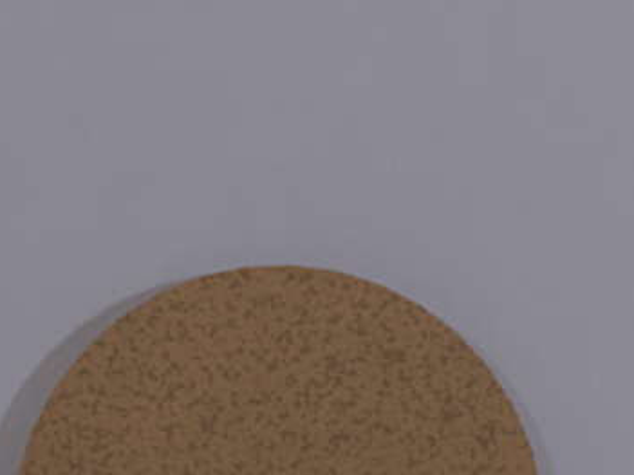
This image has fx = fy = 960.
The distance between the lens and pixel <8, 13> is 16.8 cm.
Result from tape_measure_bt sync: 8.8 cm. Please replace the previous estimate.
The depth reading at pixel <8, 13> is 8.8 cm.
